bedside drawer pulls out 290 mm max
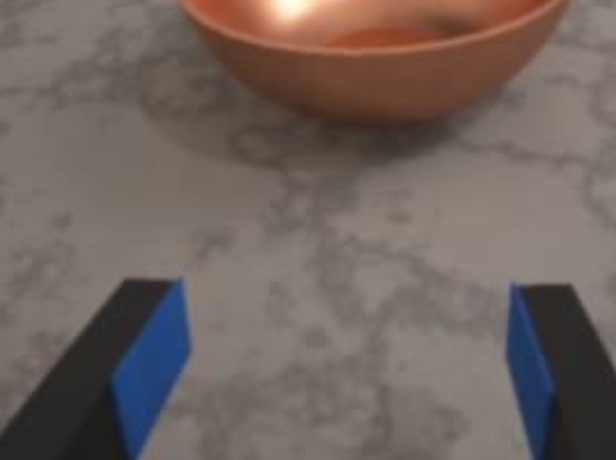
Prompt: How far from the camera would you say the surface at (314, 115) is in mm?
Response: 220 mm

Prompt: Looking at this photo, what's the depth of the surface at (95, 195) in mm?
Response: 242 mm

